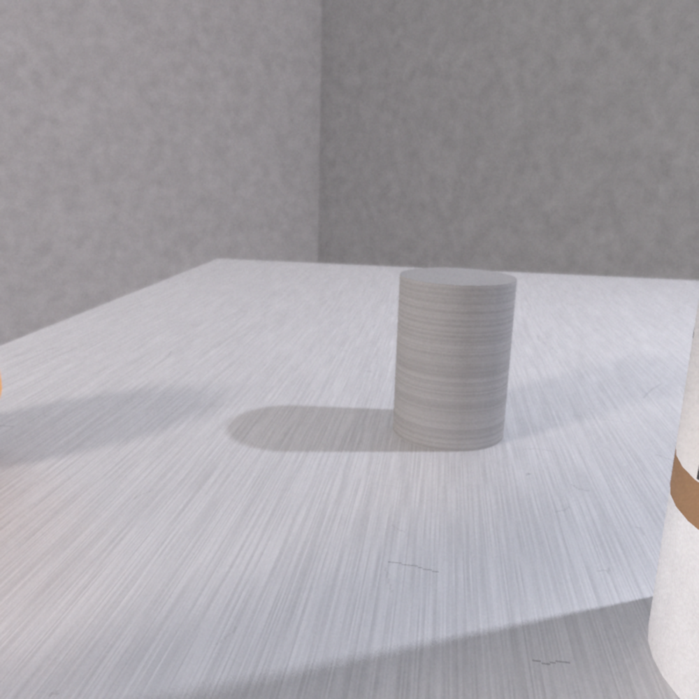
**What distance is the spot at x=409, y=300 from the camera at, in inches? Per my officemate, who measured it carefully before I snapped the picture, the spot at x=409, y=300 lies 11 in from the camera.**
From what you told me, 11 in.

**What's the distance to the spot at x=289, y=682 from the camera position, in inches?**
6.1 in.

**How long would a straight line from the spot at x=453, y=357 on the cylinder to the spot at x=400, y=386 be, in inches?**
It comes to 1.1 in.

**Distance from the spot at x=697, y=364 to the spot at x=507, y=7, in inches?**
I get 130.7 in.

